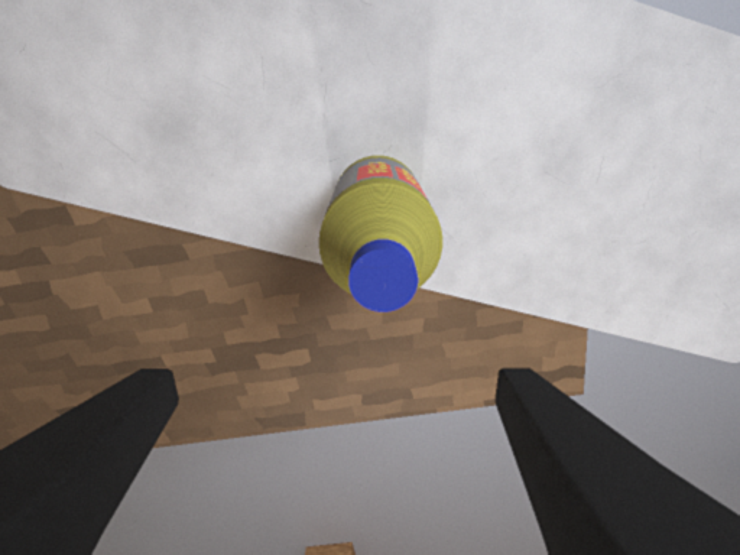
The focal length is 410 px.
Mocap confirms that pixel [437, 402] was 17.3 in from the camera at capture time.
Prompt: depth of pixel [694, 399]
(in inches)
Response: 60.3

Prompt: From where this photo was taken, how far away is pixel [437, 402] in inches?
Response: 17.3

